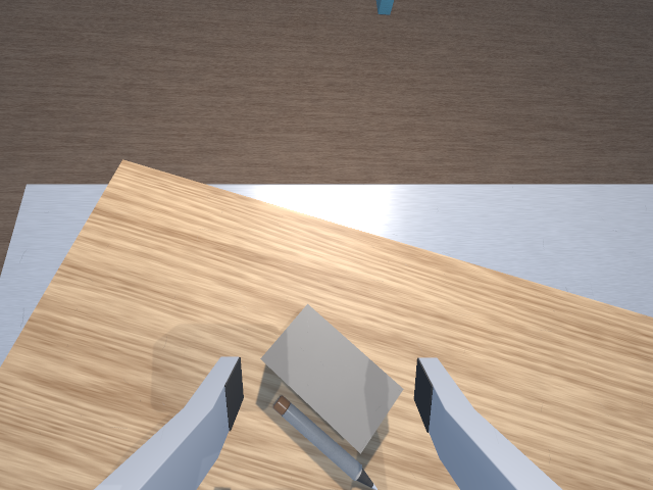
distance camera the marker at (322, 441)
7.9 in
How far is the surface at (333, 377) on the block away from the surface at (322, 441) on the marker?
2.4 in
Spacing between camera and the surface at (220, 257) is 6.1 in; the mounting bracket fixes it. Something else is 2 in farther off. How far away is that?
8.1 in
